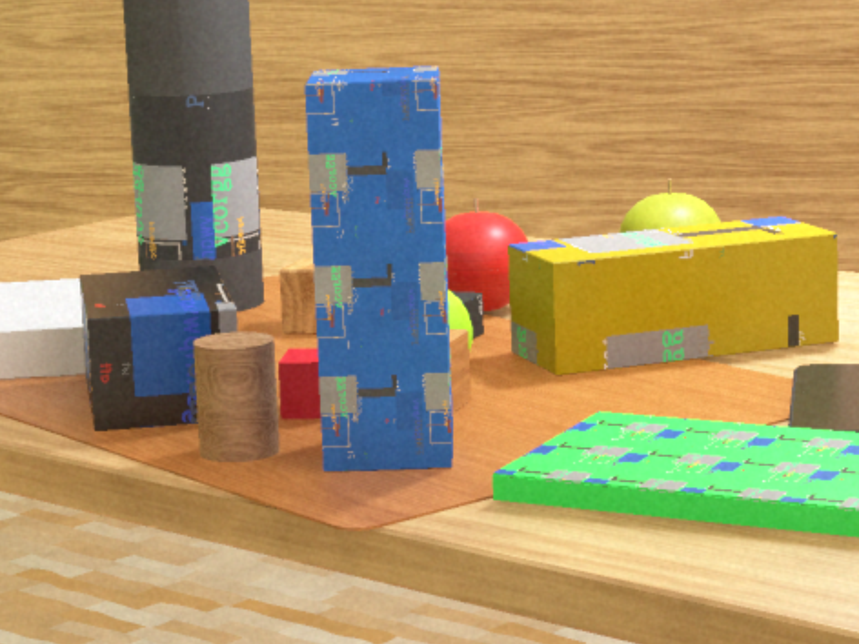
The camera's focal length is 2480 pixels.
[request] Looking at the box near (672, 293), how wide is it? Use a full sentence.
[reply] The physical width of the box near (672, 293) comes out to 8cm.
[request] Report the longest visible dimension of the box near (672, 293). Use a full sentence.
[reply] The true length of the box near (672, 293), not its pixel size, is 21cm.
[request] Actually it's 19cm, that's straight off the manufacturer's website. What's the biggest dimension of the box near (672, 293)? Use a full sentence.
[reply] Along its longest axis, the box near (672, 293) measures 19cm.
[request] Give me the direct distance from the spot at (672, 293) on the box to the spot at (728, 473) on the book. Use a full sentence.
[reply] In the real scene, the spot at (672, 293) on the box and the spot at (728, 473) on the book are separated by 29cm, point to point.
